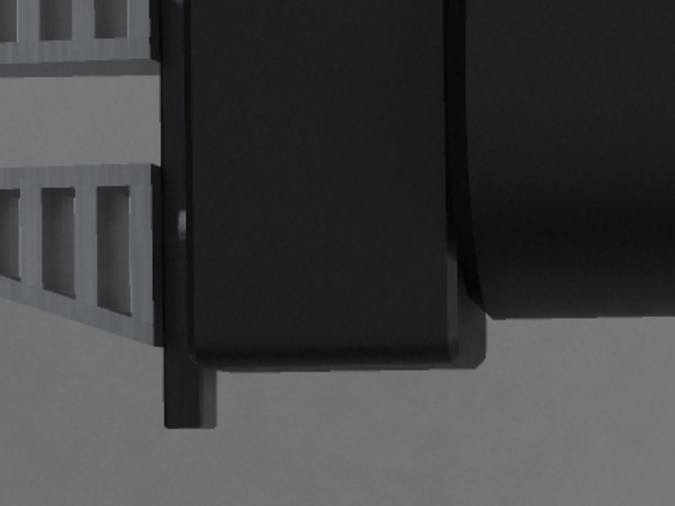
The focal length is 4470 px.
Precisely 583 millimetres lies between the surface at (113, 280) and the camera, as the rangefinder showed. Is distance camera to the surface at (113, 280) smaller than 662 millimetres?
yes
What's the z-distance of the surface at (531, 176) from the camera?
551 millimetres
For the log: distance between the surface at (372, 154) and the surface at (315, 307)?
20 millimetres
